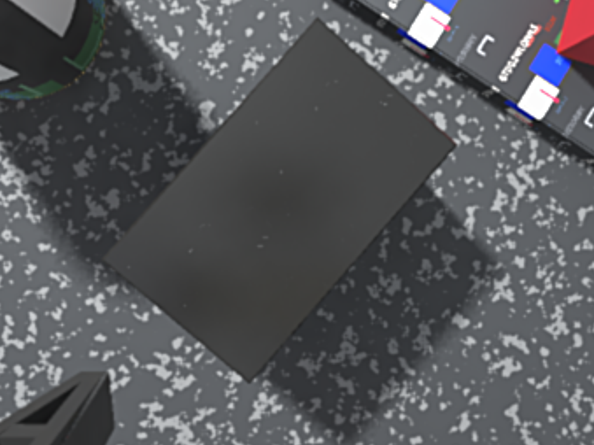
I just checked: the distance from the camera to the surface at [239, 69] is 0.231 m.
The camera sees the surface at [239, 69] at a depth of 0.231 m.
